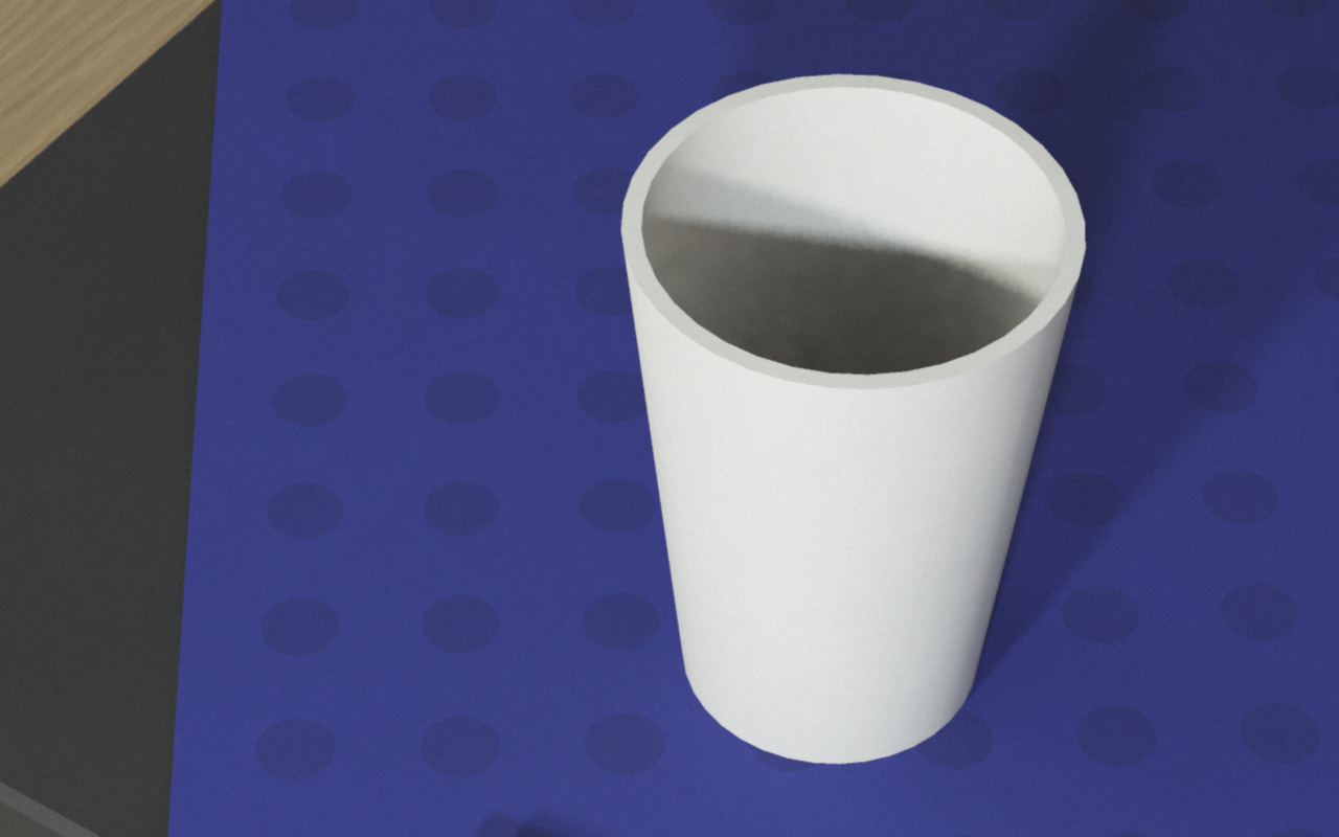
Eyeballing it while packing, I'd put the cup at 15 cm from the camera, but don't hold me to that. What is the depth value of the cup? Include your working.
Physical span ≈ 6.2 cm
Edges: (642, 365), (1028, 465)
Apparent span = √((1028 - 642)² + (465 - 365)²) = 399 px
Focal length ≈ 4370 px
Depth = focal length · physical span / apparent span = 4370 · 6.2 / 399 = 67.9 cm
